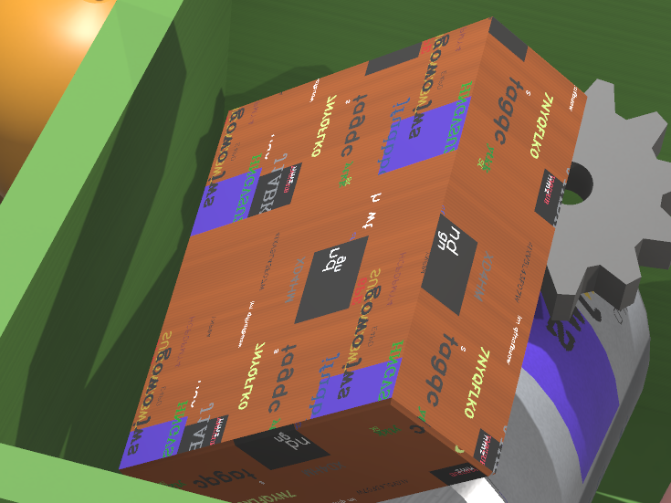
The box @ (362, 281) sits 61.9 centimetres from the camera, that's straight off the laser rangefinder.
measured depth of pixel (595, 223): 69.9 centimetres
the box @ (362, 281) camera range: 61.9 centimetres
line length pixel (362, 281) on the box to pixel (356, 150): 3.5 centimetres
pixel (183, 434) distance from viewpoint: 63.4 centimetres
